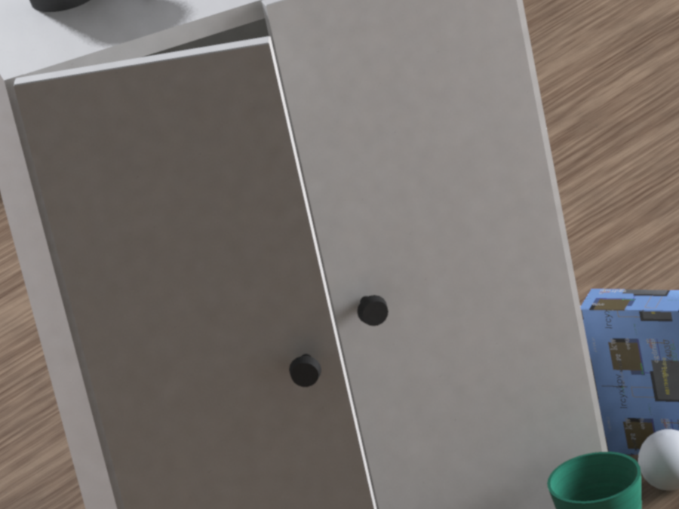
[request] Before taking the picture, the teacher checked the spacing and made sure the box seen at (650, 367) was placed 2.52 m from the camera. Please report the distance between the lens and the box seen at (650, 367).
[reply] 2.52 m
